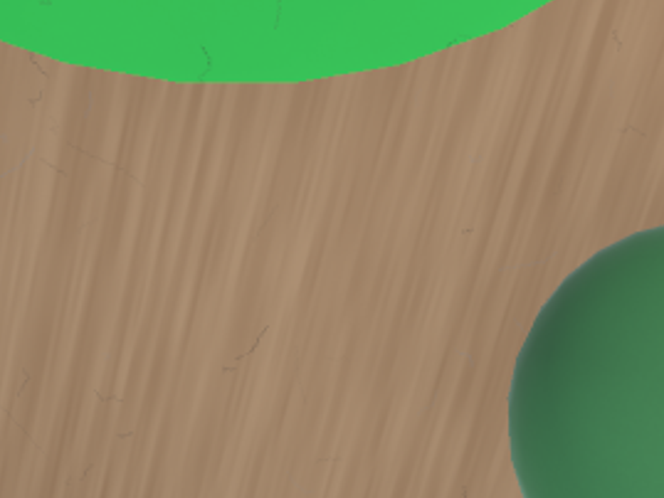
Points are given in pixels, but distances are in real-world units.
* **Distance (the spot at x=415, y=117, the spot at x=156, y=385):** 2.8 inches
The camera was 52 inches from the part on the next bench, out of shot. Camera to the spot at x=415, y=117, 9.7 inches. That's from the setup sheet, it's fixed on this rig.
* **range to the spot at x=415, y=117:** 9.7 inches
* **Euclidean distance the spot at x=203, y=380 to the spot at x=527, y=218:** 2.9 inches
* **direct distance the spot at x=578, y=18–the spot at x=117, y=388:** 4.6 inches
